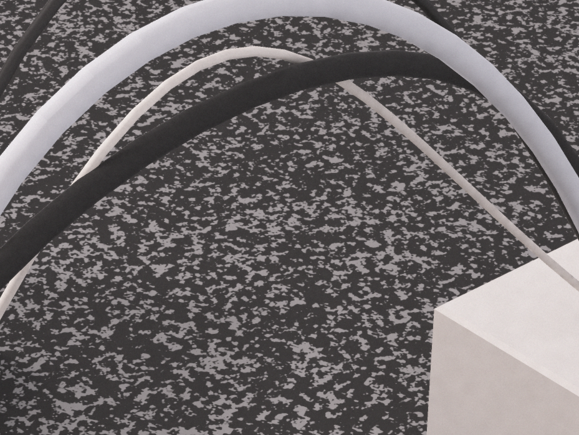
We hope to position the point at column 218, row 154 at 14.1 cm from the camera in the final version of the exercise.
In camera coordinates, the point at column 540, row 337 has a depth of 99 cm.
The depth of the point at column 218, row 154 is 125.8 cm.
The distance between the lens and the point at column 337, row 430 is 105.7 cm.
